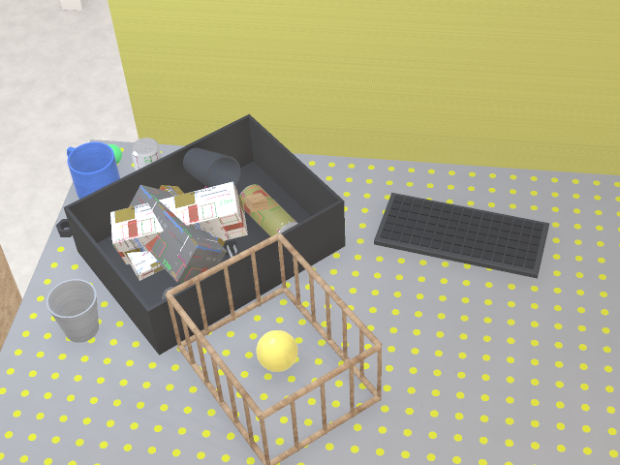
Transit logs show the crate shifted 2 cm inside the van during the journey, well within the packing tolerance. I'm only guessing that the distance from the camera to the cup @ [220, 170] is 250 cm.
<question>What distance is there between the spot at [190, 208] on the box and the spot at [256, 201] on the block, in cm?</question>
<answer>14</answer>
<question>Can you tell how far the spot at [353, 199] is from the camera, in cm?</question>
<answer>196</answer>
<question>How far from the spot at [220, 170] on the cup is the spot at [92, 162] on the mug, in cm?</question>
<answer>29</answer>
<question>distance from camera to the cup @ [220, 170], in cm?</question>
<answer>189</answer>
